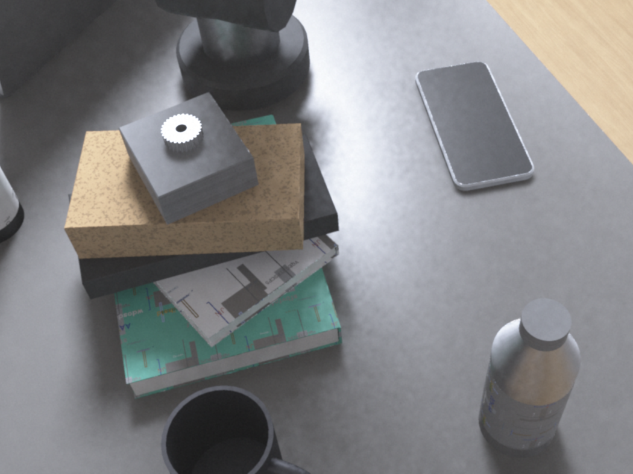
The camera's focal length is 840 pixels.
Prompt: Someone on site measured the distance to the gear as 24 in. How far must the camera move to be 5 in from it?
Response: 19 in.

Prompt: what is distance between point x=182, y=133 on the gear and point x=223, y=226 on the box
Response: Approximately 2.9 in.

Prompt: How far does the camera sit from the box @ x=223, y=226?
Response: Approximately 24.3 in.

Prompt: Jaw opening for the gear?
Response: Approximately 1.1 in.

